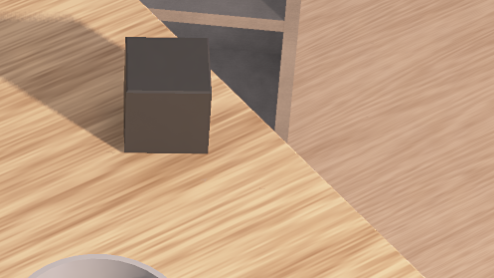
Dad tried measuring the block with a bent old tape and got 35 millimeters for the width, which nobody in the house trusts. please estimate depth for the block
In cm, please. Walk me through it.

Real size ~ 4.6 cm
Opposite edges: (123, 95), (211, 95)
Apparent size = 211 - 123 = 88 px
Focal length ~ 2250 px
Depth = focal length * real size / apparent size = 2250 * 4.6 / 88 = 117.6 cm
